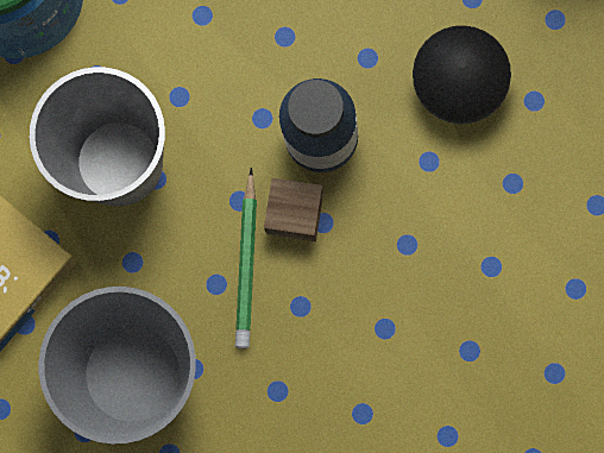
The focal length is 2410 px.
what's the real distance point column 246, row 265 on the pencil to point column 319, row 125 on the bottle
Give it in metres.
0.12 m

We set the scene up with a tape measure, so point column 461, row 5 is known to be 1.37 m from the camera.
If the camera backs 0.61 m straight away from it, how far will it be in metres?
1.98 m

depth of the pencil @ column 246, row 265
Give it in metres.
1.35 m

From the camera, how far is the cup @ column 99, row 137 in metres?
1.36 m

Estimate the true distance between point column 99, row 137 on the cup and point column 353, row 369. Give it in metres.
0.19 m

